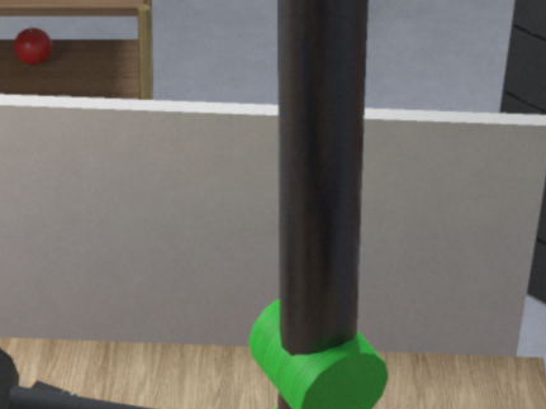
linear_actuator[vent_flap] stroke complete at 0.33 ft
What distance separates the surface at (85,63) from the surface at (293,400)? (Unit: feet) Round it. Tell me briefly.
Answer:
Approximately 5 ft.
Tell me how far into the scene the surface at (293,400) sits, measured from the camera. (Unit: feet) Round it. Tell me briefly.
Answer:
It's 5 ft away.
